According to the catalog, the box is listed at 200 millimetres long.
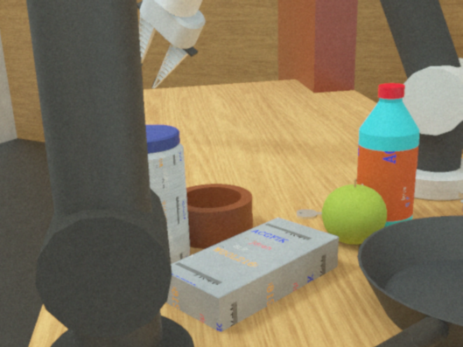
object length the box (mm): 200
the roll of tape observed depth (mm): 744
